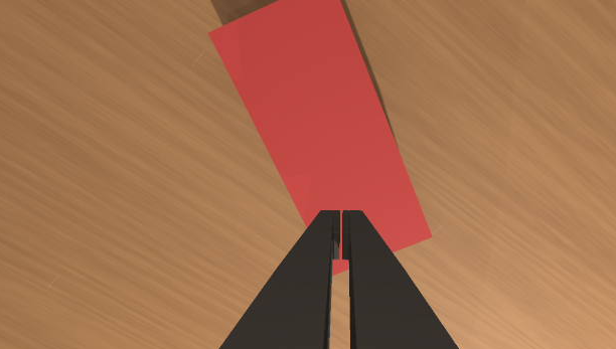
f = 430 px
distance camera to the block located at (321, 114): 20.3 cm
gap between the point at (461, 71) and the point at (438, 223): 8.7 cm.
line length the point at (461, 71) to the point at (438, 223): 8.7 cm
